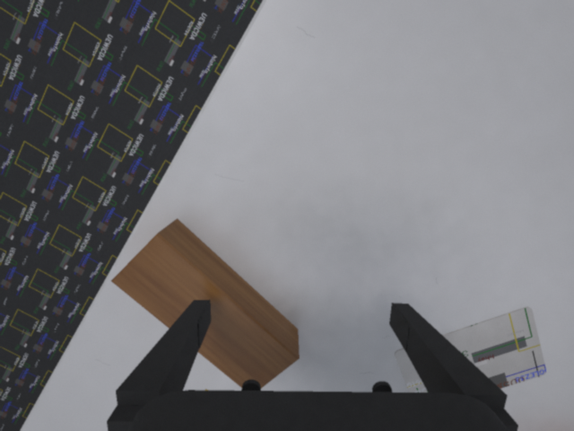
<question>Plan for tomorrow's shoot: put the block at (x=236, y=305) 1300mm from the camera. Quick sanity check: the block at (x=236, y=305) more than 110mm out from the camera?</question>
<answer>Yes</answer>
